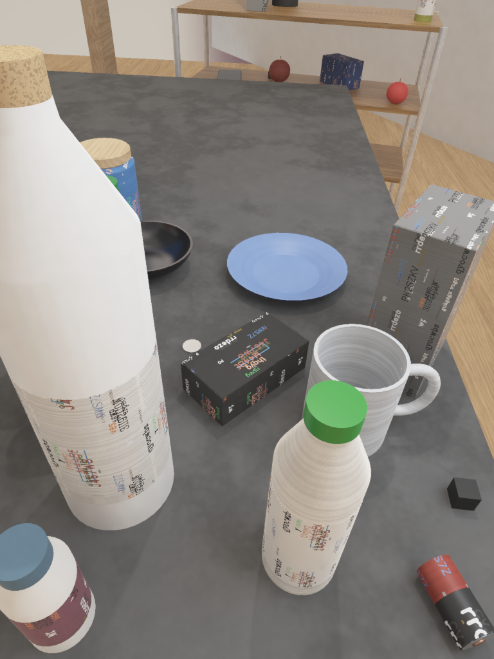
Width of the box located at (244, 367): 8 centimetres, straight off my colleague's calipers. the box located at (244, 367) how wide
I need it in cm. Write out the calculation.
Actual size = 8.0 cm, as given
There's nothing to calculate: the width is 8.0 cm.
